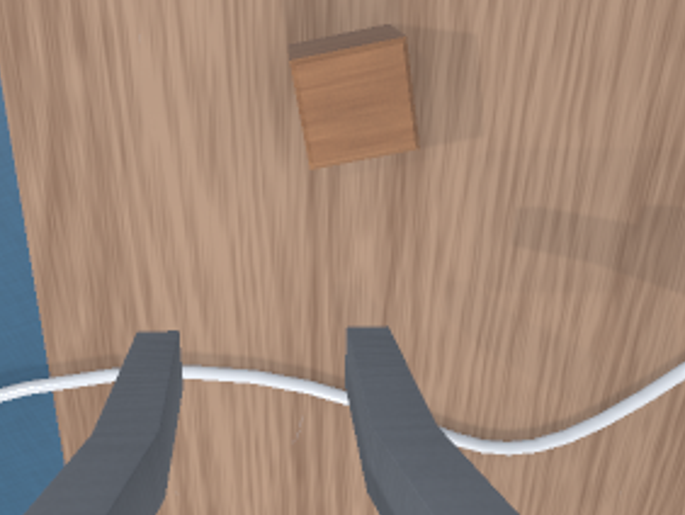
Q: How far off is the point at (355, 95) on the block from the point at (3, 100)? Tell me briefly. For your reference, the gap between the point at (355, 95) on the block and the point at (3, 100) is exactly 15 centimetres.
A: 15 centimetres
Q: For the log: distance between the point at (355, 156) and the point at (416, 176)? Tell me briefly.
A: I get 5.7 centimetres.
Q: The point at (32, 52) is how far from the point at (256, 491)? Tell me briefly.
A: I get 25.3 centimetres.
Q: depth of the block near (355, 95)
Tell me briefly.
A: The depth is 23.9 centimetres.
